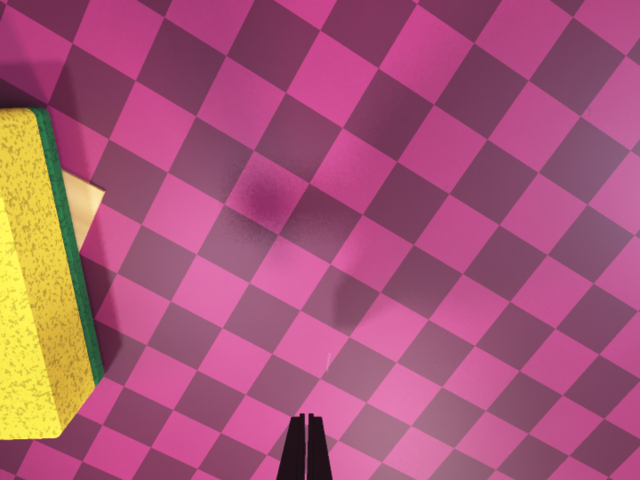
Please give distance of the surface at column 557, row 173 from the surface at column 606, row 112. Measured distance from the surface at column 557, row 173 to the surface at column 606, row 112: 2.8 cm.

2.8 cm.

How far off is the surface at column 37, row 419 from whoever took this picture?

17.5 cm.

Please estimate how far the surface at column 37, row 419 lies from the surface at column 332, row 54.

17.3 cm.

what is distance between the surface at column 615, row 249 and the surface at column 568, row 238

2.1 cm.

